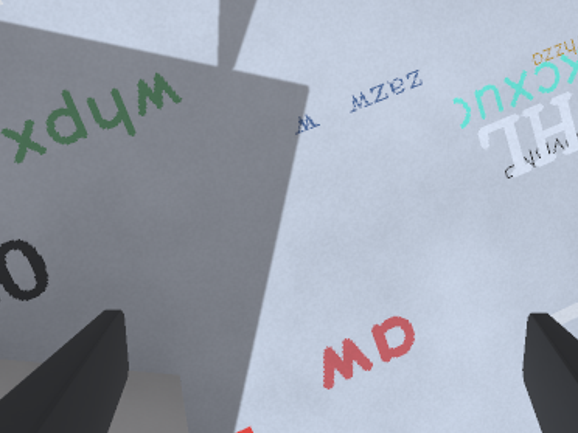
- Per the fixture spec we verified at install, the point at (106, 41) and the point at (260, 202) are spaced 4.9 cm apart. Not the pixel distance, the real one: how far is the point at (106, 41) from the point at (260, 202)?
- 4.9 cm.
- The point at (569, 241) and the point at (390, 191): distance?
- About 5.2 cm.
